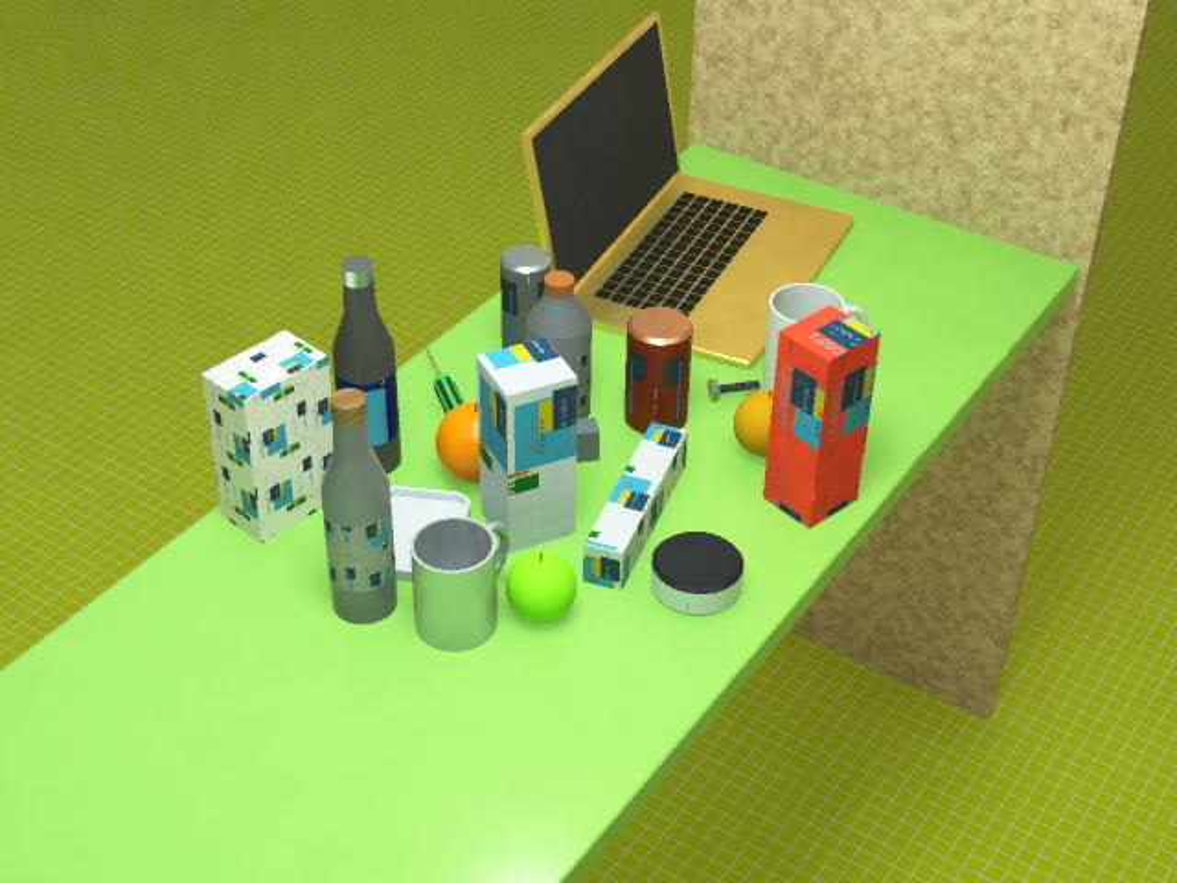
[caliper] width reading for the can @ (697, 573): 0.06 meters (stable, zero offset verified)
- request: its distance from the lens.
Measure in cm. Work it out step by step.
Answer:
Real size = 6.0 cm, as given
Opposite edges: (651, 573), (742, 573)
Apparent size = 742 - 651 = 91 px
Focal length ≈ 1770 px
Distance from the camera = focal length * real size / apparent size = 1770 * 6.0 / 91 = 116.7 cm
